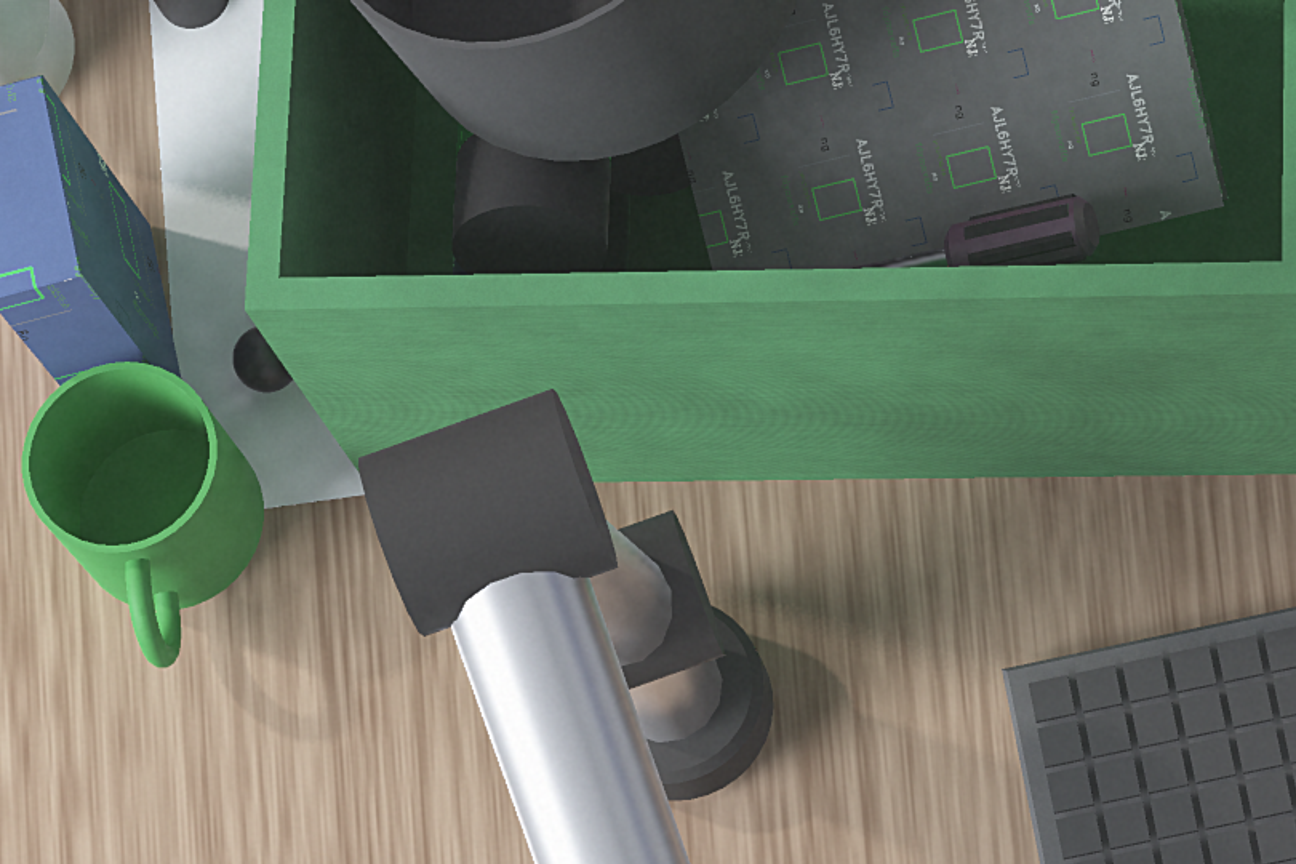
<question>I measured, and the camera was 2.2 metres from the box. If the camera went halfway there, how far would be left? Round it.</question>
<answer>1.1 metres.</answer>
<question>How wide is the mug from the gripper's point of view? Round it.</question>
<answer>About 0.1 metres.</answer>
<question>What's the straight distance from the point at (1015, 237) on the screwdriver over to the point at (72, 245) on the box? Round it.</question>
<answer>About 0.4 metres.</answer>
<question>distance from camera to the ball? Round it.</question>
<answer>About 2.3 metres.</answer>
